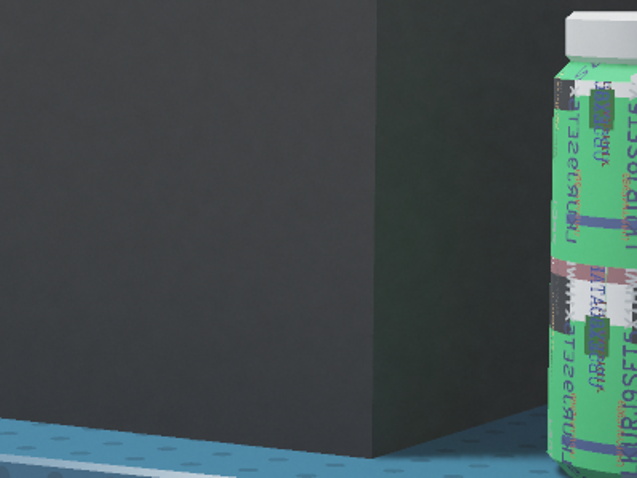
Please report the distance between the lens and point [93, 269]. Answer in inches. 34.6 in
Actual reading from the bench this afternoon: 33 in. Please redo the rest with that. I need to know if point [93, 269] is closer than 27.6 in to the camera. no
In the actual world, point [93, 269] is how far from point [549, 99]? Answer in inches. 6.6 in
